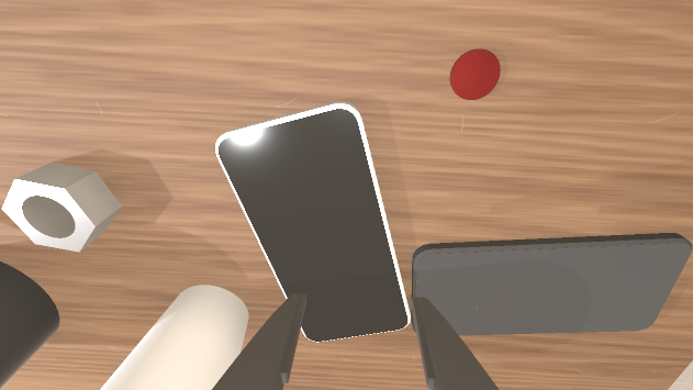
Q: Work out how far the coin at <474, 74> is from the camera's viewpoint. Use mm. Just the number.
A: 138
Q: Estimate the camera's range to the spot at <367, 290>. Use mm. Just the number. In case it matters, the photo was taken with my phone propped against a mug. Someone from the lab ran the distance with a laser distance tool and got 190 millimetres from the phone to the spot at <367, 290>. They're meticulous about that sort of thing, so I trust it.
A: 190
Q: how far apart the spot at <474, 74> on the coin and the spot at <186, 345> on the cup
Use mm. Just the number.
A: 188
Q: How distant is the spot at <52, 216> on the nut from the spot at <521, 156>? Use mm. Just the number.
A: 244
